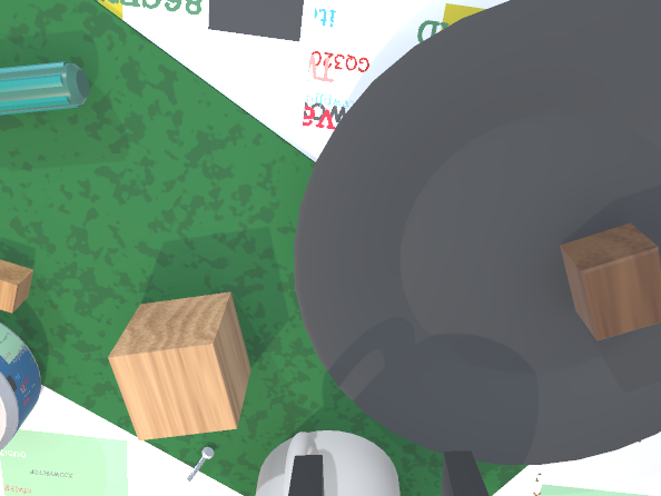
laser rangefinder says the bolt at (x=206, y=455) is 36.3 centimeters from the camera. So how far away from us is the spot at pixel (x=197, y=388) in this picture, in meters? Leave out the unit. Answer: 0.289
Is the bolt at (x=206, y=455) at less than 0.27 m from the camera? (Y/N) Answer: N
